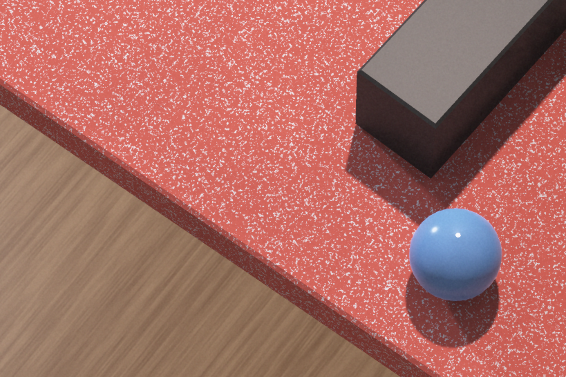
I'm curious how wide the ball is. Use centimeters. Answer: 4.2
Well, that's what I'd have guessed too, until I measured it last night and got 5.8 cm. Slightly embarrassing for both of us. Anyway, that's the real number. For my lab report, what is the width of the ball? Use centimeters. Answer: 5.8
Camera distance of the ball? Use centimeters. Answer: 139.6
